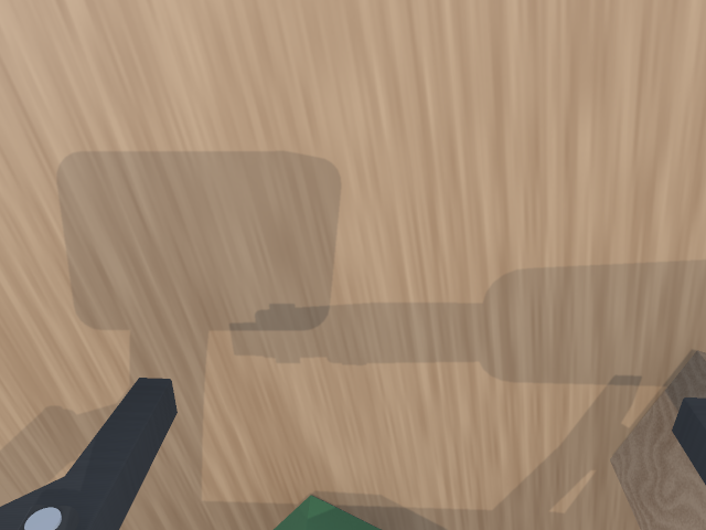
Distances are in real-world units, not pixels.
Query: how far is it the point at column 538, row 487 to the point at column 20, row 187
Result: About 147mm.
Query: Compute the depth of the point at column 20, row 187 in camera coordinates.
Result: About 115mm.
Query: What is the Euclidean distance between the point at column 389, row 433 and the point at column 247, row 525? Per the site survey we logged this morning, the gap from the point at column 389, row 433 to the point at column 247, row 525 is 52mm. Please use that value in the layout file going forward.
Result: 52mm.
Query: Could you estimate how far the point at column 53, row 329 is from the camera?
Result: About 122mm.
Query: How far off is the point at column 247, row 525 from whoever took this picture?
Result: About 152mm.
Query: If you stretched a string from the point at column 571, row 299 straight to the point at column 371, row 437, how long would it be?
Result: About 58mm.
